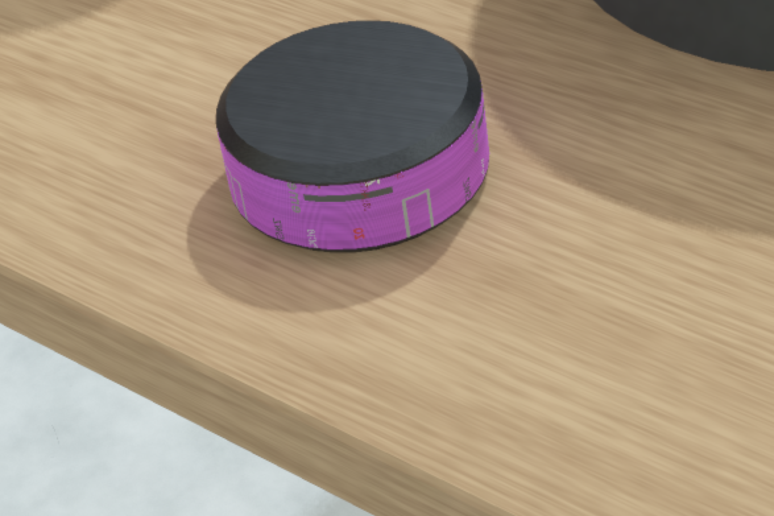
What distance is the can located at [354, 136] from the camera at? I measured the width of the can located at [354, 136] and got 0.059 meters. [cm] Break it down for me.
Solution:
True span = 5.9 cm (as stated)
Opposite edges: (223, 155), (484, 118)
Span in the image = √((484 − 223)² + (155 − 118)²) = 264 px
Focal length ≈ 1920 px
Depth = focal length × true span / span in the image = 1920 × 5.9 / 264 = 42.9 cm
